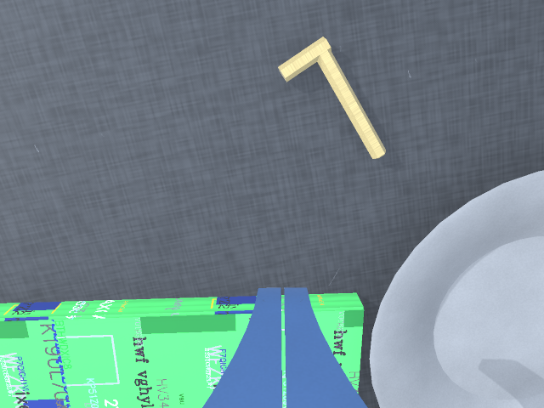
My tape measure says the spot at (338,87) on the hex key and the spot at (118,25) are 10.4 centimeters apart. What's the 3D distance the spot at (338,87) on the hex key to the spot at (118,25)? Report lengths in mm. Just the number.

104

